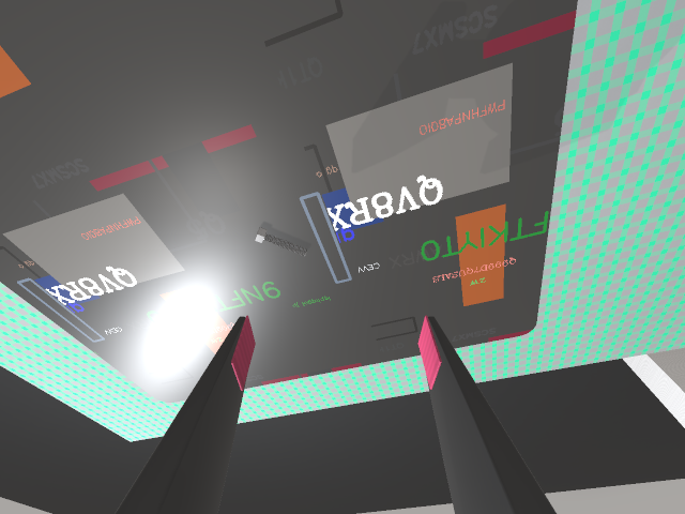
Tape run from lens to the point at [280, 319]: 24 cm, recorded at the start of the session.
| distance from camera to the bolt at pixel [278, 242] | 19 cm |
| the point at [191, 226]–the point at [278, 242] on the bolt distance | 6 cm |
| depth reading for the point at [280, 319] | 24 cm |
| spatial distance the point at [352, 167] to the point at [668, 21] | 15 cm |
